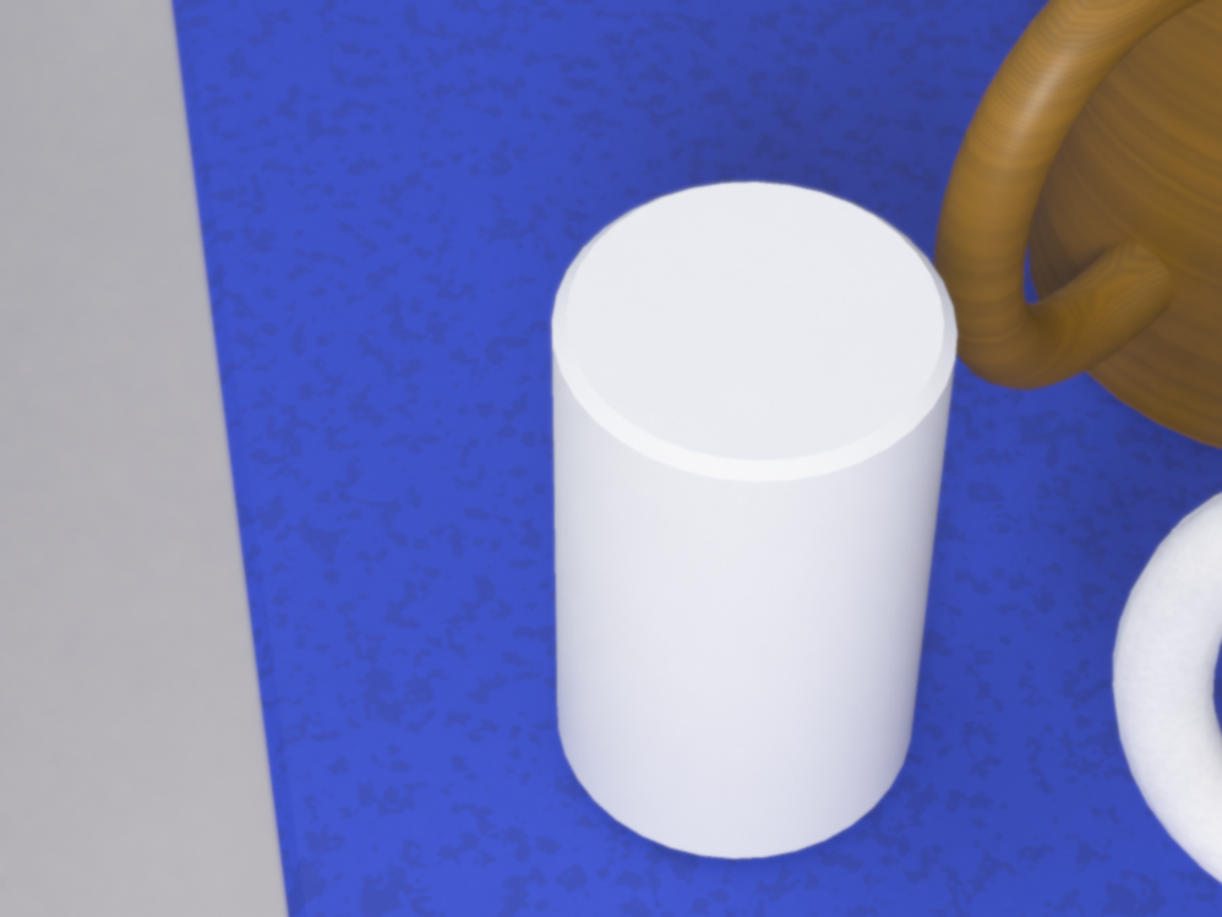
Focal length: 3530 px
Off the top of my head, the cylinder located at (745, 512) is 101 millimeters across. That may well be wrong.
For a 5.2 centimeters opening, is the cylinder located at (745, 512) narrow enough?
Yes
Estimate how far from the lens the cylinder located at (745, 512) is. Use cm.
Roughly 34.5 centimeters
